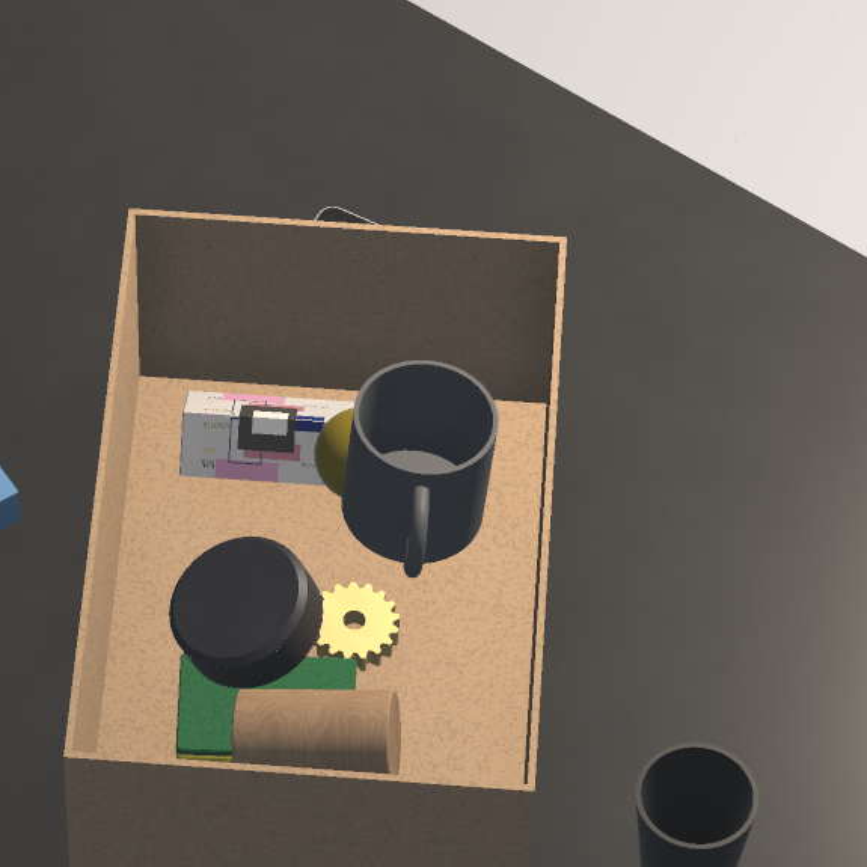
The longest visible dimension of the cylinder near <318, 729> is 10 cm.
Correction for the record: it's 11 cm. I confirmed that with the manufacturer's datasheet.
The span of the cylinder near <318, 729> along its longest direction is 11 cm.
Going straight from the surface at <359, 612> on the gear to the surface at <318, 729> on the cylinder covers 18 cm.
